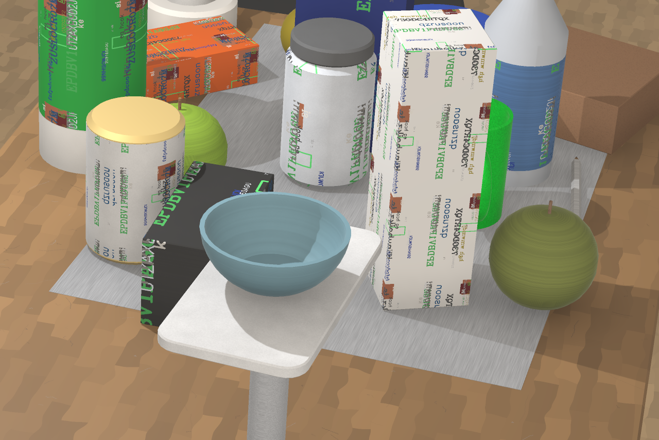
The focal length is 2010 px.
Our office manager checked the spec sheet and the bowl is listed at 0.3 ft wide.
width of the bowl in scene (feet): 0.3
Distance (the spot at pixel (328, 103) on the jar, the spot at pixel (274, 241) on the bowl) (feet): 1.3
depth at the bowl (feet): 4.3
